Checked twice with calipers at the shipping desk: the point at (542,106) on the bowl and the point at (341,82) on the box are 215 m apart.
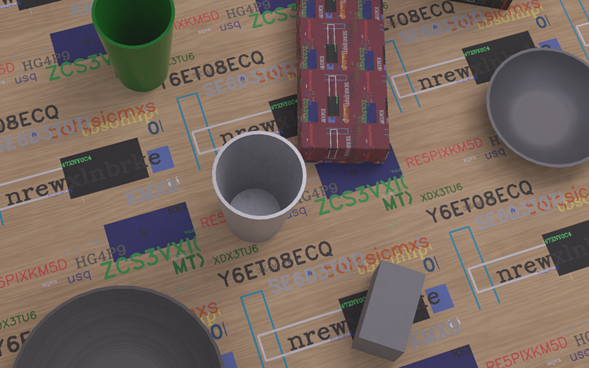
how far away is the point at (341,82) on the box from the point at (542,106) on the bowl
It looks closer to 215 mm, so I'd double-check that 215 m.
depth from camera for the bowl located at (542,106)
983 mm
